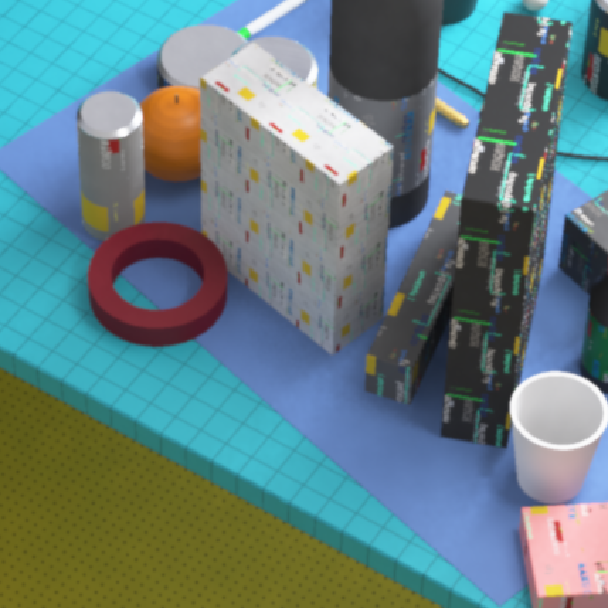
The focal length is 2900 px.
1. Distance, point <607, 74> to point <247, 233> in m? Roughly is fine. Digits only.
0.4
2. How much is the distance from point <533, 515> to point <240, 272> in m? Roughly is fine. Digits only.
0.3
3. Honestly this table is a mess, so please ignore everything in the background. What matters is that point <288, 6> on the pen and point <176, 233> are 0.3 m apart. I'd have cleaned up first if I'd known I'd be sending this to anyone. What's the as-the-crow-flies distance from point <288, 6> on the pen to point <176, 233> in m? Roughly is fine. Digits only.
0.3
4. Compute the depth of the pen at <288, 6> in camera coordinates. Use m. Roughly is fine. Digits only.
2.6
